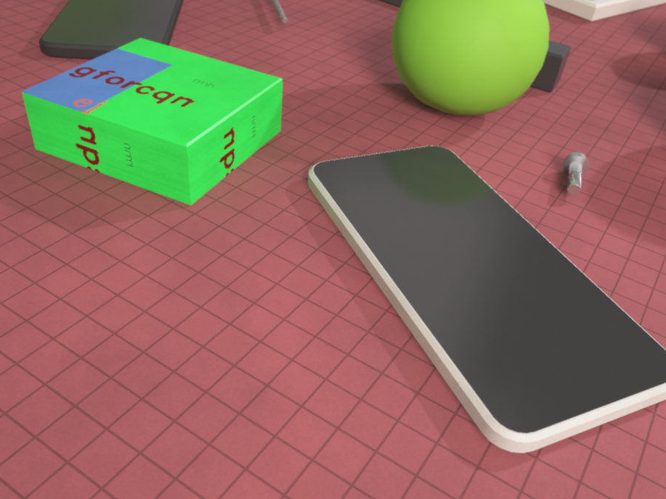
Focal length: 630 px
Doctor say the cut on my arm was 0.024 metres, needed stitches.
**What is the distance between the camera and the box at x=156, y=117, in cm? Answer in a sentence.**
The box at x=156, y=117 has a depth from the camera of 25.4cm.

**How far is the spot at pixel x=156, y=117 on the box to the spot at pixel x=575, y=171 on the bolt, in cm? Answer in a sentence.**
Measured point to point, the spot at pixel x=156, y=117 on the box and the spot at pixel x=575, y=171 on the bolt are 18.9cm apart.

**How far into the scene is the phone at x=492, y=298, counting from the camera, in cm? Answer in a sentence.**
Along the camera's viewing axis, the phone at x=492, y=298 is 21.6cm out.

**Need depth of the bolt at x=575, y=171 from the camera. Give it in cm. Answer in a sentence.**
The z-distance from the camera to the bolt at x=575, y=171 is 29.1cm.

